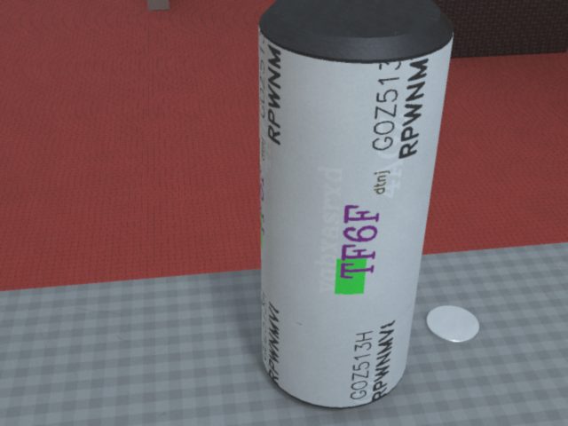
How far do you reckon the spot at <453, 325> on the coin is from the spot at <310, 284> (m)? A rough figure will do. 0.09 metres
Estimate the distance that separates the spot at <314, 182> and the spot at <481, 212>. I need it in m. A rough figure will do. 1.37 metres
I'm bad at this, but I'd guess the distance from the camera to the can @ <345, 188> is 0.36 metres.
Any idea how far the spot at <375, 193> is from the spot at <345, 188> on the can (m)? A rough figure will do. 0.01 metres
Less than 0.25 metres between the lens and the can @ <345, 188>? yes
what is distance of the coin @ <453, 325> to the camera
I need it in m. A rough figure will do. 0.29 metres
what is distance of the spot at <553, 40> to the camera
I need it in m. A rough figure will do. 2.21 metres
